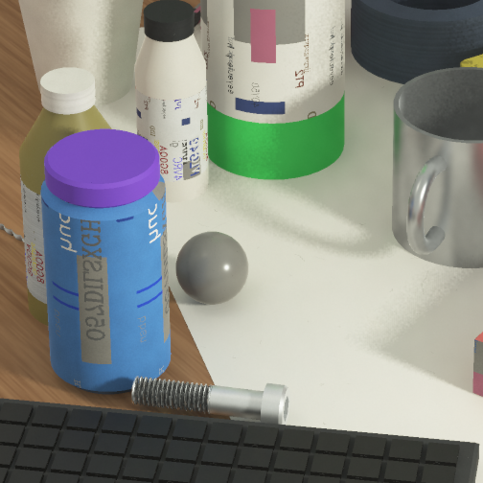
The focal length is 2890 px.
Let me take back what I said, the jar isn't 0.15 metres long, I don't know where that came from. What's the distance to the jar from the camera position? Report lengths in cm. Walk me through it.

Physical size ≈ 14.4 cm
Endpoints: (101, 129), (109, 392)
Size in the image = √((109 − 101)² + (392 − 129)²) = 263 px
Depth = focal length × physical size ÷ size in the image = 2890 × 14.4 ÷ 263 = 158.2 cm
